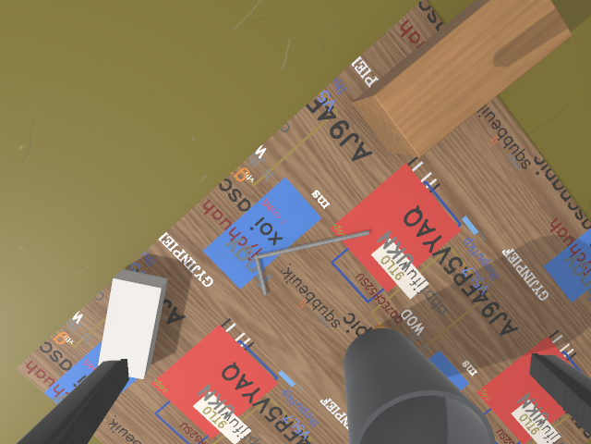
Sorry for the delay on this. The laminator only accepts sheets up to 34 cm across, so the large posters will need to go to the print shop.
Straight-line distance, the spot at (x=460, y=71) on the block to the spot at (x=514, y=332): 21 cm.
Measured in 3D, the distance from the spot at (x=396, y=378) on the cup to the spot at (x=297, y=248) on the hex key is 11 cm.
